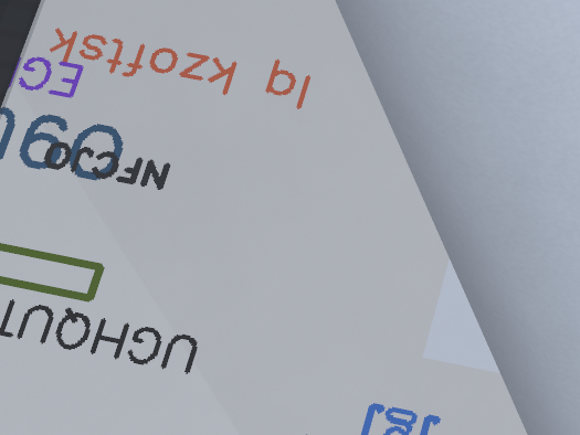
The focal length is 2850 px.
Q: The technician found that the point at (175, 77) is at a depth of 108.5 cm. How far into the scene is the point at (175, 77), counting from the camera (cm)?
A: That's 108.5 centimetres.
